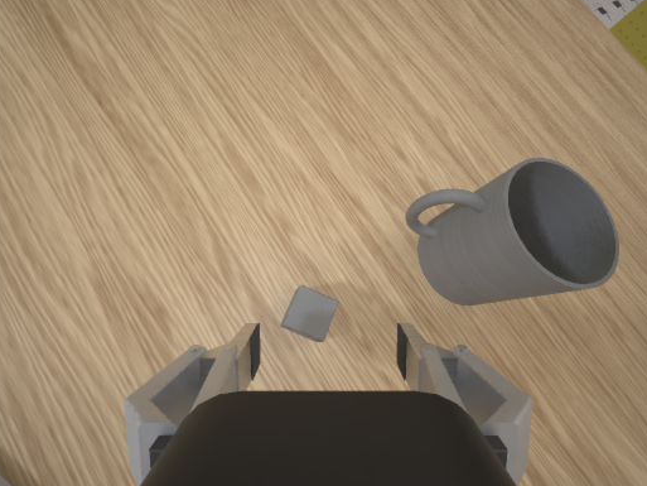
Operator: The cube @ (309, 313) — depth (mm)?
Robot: 206
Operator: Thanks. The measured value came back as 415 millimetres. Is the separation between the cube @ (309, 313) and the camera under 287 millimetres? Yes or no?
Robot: no
